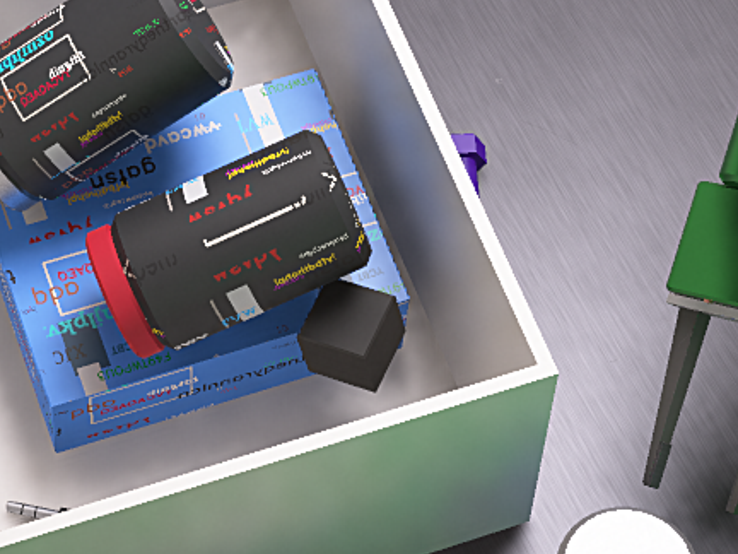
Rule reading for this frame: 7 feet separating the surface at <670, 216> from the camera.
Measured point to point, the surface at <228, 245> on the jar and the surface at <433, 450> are 0.7 feet apart.
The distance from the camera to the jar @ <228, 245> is 6.1 feet.
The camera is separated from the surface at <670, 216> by 7 feet.
